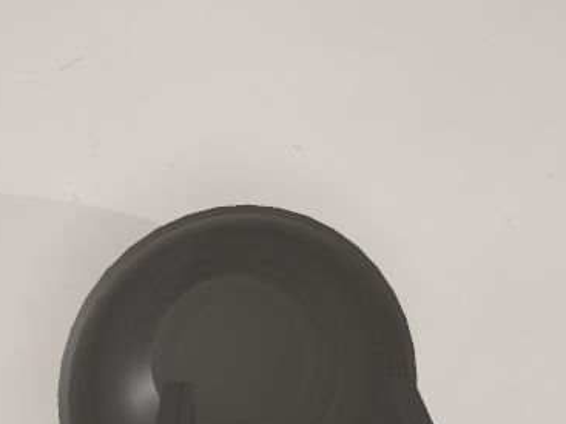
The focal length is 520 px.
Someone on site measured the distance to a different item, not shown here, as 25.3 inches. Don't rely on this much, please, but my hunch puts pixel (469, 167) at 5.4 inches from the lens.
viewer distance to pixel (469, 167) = 9.1 inches.
